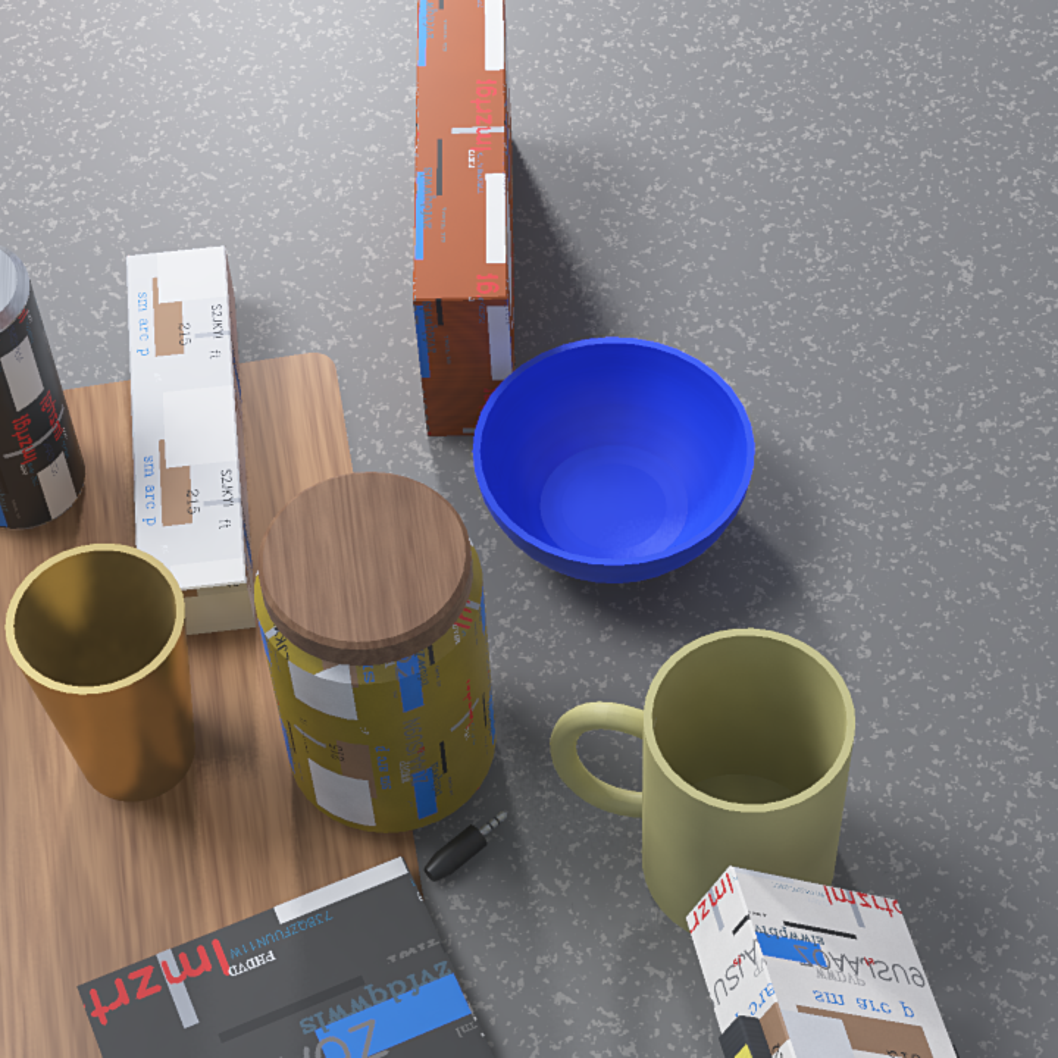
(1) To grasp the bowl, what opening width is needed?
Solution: For the bowl, the width is 11.7 cm.
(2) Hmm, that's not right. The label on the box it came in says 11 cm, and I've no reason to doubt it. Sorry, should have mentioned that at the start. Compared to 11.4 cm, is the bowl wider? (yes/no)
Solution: no
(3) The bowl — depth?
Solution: The distance between the lens and the bowl is 105 cm.
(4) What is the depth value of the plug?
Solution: The plug has a depth from the camera of 94.4 cm.
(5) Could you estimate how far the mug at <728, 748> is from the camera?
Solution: The distance between the lens and the mug at <728, 748> is 95.1 cm.
